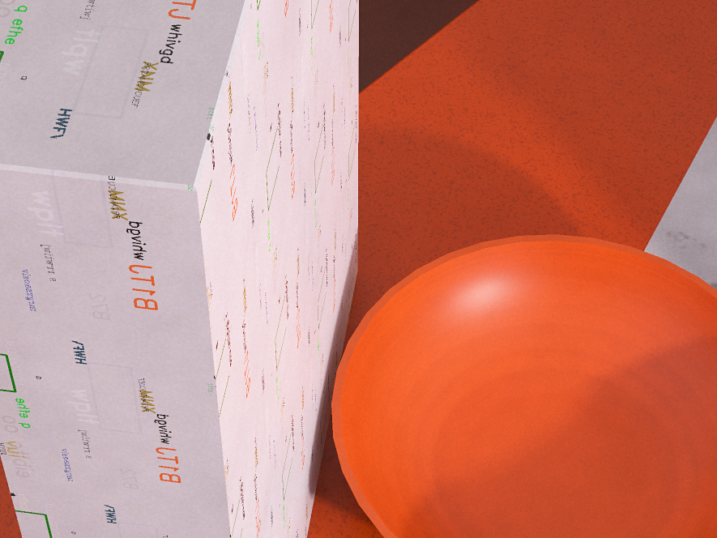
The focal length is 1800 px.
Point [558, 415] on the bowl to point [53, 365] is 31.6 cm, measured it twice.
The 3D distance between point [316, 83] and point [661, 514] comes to 23.3 cm.
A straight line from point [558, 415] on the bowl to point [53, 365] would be 31.6 cm long.
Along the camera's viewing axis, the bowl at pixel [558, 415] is 70.1 cm out.
